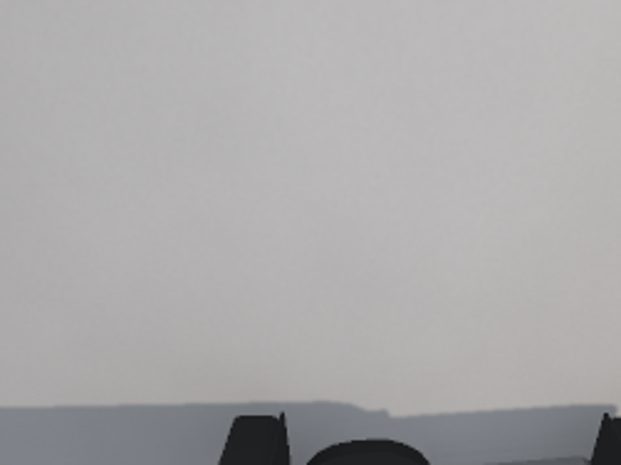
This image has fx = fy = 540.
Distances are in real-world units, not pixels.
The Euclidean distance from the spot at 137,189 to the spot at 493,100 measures 4.6 cm.
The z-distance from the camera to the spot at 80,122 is 7.1 cm.
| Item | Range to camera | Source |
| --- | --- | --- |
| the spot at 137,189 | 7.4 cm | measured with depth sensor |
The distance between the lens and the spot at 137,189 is 7.4 cm.
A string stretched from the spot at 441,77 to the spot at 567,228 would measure 2.6 cm.
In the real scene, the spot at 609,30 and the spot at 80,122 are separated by 6.2 cm, point to point.
